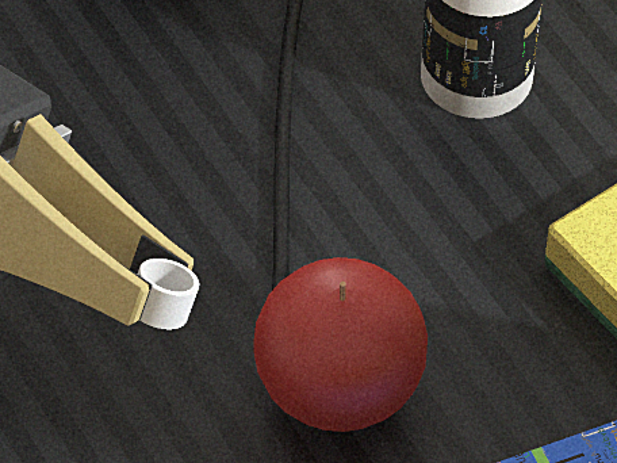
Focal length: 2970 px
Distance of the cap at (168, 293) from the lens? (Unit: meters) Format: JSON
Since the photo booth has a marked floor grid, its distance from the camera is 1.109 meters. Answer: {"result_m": 1.109}
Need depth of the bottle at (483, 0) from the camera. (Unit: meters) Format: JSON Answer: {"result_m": 1.268}
